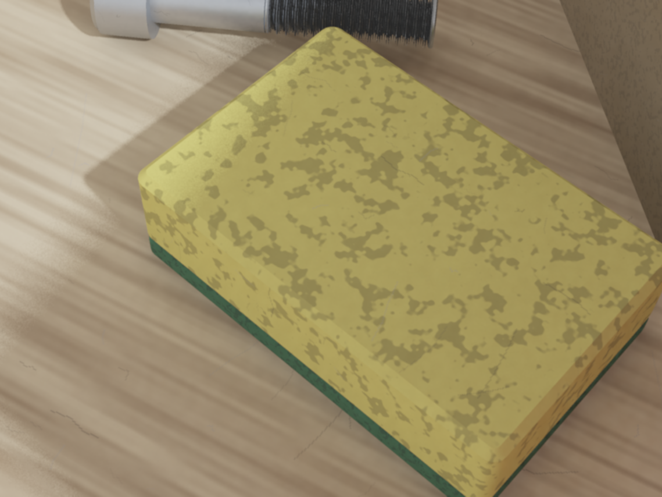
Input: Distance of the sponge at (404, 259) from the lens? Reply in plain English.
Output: That's 0.248 m.
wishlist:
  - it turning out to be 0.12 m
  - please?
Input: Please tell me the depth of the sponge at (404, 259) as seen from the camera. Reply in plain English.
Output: 0.248 m.
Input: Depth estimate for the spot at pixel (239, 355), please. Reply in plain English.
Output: Estimated at 0.269 m.
